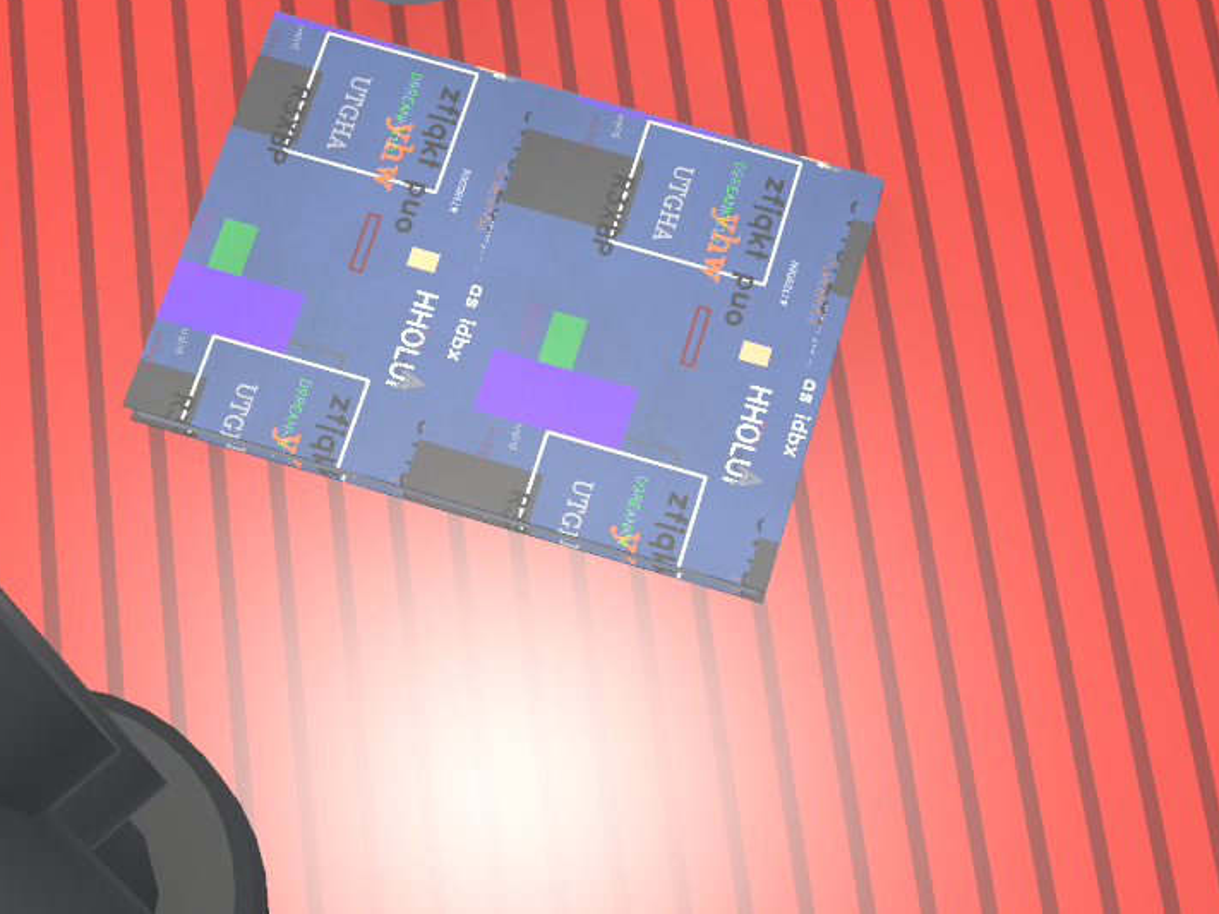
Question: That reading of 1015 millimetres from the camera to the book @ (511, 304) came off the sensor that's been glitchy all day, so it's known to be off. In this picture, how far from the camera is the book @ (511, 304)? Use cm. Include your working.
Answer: Physical size ≈ 12.2 cm
Edge pixels: (440, 510), (562, 90)
Size in the image = √((562 − 440)² + (510 − 90)²) = 437 px
Focal length ≈ 2750 px
Distance = focal length × physical size / size in the image = 2750 × 12.2 / 437 = 76.8 cm
